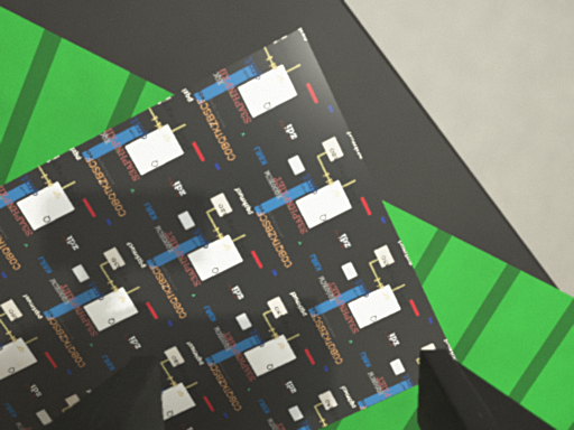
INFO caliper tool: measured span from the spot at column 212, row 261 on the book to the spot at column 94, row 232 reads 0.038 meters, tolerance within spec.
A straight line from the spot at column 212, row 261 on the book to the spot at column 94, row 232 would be 0.038 meters long.
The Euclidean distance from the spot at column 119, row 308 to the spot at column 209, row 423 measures 0.051 meters.
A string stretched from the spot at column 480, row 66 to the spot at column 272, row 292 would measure 0.733 meters.
